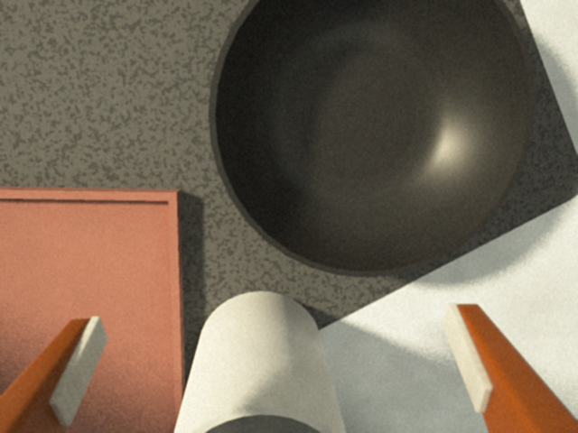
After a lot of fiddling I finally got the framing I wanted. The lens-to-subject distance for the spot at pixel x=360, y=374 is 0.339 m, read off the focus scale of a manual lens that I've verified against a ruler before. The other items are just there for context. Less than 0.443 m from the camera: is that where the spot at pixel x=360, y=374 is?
Yep.

